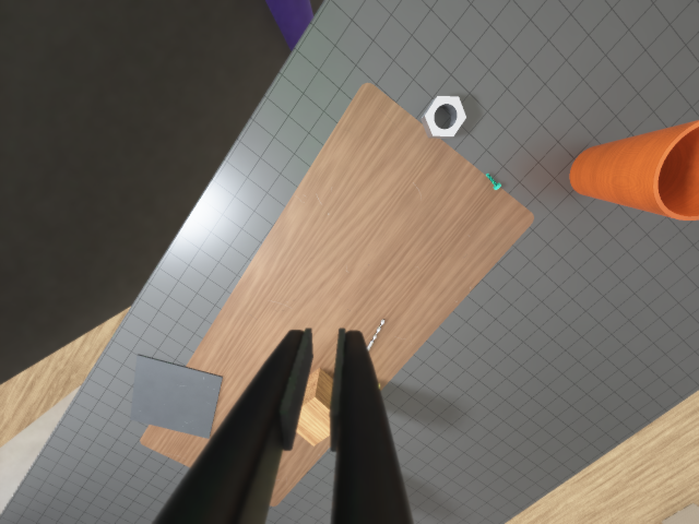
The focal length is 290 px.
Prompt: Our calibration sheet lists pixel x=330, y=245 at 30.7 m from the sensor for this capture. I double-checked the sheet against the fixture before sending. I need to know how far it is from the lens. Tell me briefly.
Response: That 30.7 m doesn't fit this picture. I'd estimate 30.7 cm.

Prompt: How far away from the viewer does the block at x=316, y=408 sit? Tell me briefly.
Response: I'd estimate 31.1 cm.

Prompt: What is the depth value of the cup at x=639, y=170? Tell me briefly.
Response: Roughly 20.5 cm.

